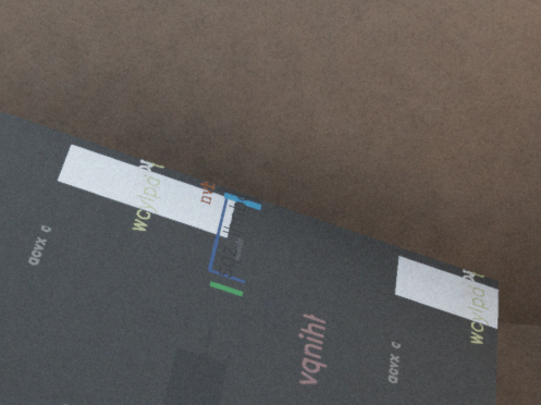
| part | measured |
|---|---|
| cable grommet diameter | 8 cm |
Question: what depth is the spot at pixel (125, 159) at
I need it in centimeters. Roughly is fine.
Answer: 44 cm.

